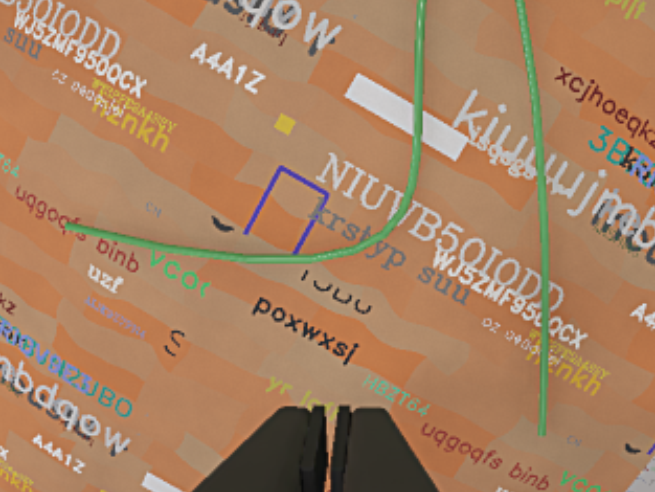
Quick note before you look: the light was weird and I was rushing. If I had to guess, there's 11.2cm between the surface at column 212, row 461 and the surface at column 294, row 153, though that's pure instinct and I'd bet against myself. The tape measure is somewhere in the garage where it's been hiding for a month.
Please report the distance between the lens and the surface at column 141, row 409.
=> 28.3cm
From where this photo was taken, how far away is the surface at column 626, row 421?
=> 25.6cm
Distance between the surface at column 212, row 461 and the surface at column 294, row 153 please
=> 15.4cm
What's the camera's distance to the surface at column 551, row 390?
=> 25.7cm
